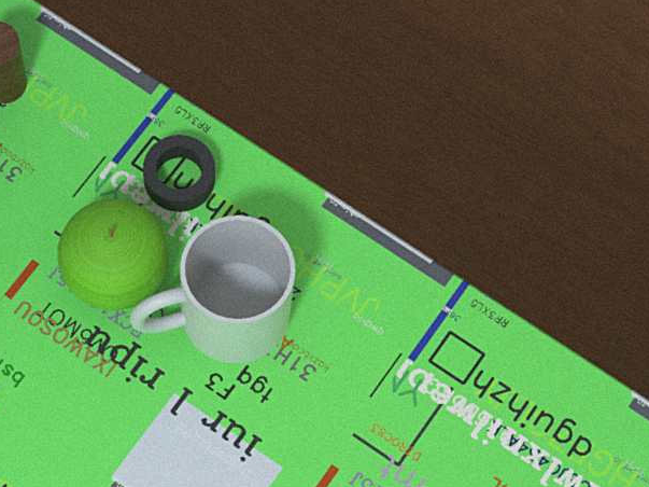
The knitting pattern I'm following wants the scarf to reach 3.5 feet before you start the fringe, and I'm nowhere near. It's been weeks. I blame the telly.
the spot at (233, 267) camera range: 4.2 feet
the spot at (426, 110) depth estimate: 7.5 feet
